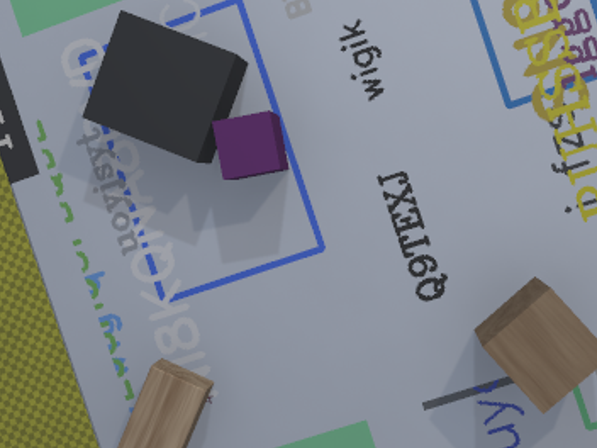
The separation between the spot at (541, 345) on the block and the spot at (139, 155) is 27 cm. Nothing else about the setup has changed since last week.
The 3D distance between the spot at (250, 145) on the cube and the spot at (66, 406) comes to 133.8 cm.
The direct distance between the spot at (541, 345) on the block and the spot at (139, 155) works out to 27 cm.
